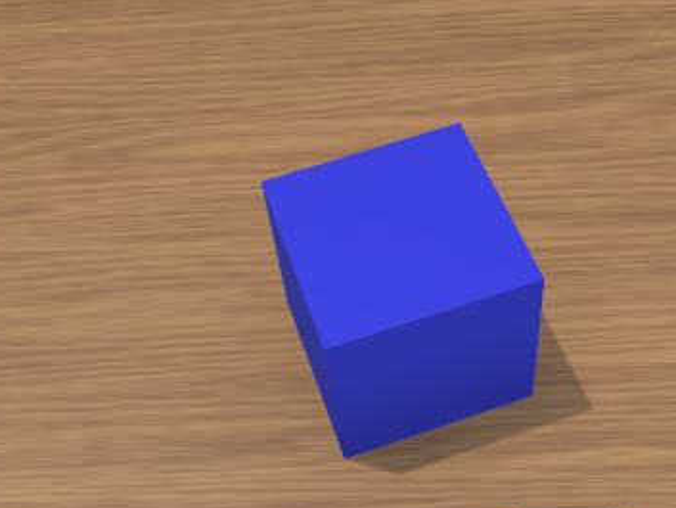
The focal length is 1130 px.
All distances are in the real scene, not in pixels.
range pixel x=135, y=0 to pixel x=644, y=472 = 9.9 in
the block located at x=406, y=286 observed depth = 10.4 in
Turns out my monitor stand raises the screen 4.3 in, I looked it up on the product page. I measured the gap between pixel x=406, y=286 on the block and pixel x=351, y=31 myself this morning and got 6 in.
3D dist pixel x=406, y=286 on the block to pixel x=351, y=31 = 6 in
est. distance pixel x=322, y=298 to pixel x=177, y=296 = 3.1 in
